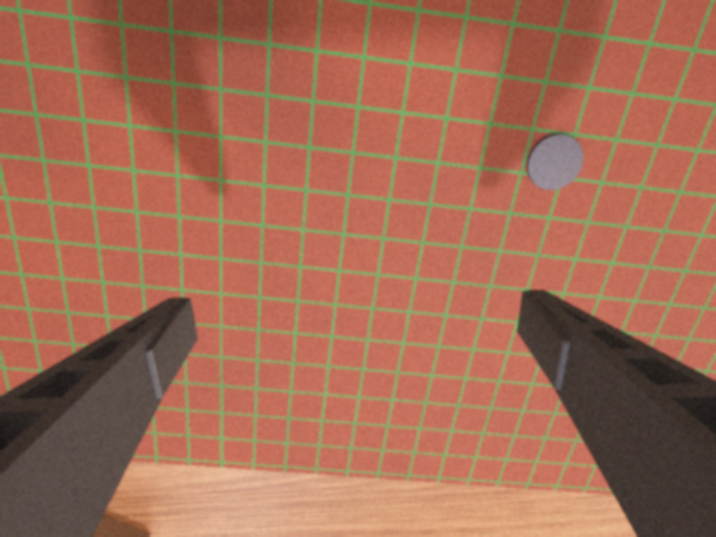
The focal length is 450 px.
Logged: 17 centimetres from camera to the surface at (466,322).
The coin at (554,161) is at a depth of 14.4 centimetres.
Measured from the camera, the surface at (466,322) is 17 centimetres away.
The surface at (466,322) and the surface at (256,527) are 14.5 centimetres apart.
